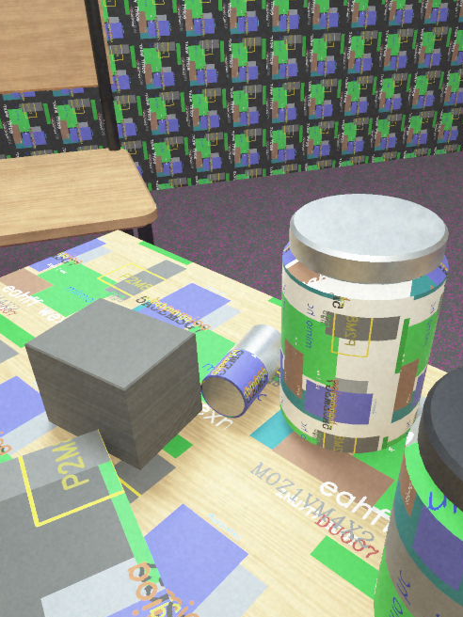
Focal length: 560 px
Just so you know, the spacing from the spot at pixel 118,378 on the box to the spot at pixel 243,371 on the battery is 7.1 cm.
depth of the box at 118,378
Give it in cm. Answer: About 25.2 cm
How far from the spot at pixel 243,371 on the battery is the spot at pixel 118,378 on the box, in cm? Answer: 7.1 cm
